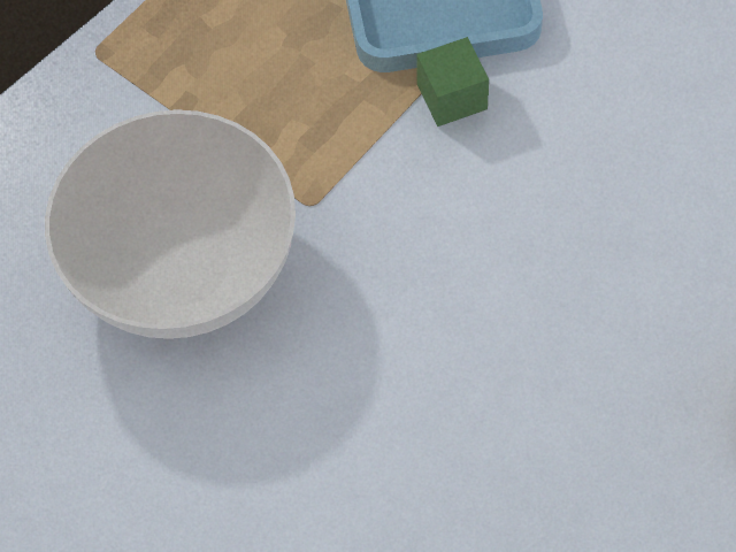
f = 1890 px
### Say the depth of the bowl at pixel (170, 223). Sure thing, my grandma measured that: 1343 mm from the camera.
1343 mm

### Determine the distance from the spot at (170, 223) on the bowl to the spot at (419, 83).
210 mm

